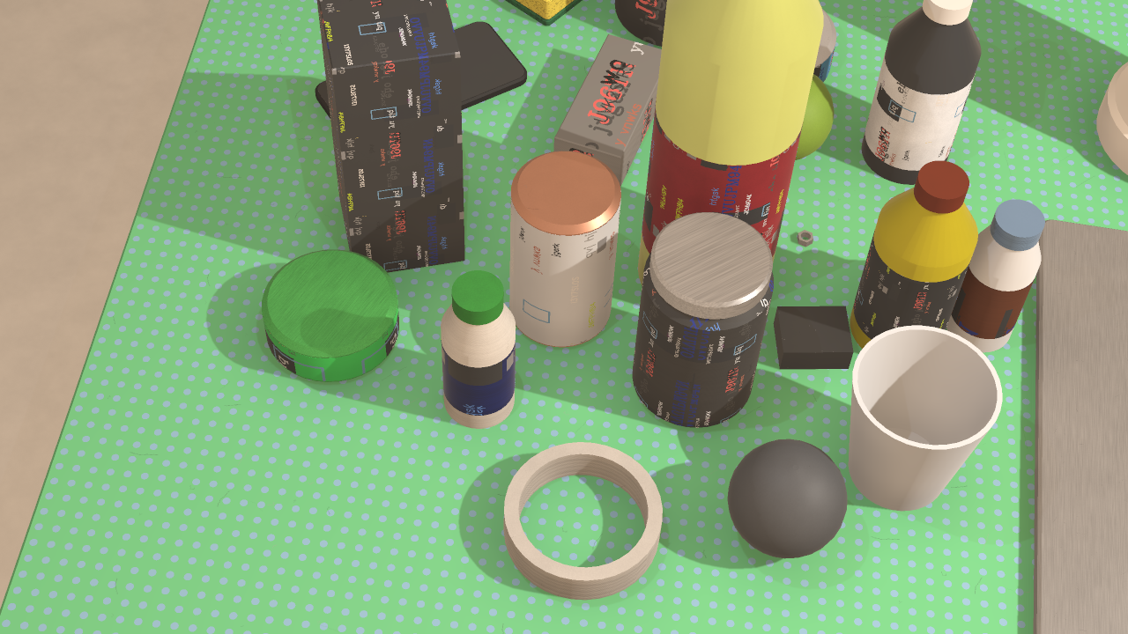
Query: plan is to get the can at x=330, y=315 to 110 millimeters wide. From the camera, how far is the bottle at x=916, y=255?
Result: 1009 millimeters
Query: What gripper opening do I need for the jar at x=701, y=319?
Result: 73 millimeters
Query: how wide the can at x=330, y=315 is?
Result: 83 millimeters
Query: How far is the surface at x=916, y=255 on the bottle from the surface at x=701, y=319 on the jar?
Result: 142 millimeters
